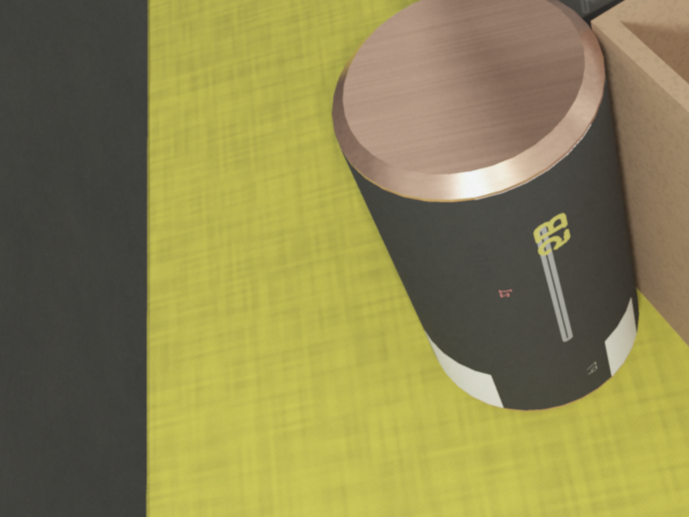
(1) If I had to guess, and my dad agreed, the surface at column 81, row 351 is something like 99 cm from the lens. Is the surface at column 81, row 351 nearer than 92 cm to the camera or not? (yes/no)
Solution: Yes.
